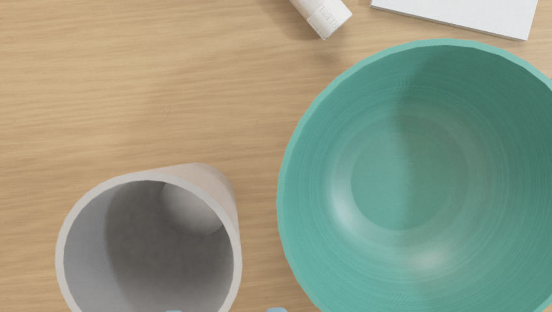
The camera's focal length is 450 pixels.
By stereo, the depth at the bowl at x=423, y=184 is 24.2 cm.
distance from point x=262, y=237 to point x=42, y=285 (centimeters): 12.5
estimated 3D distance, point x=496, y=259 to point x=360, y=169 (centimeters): 8.1
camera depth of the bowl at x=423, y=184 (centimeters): 24.2
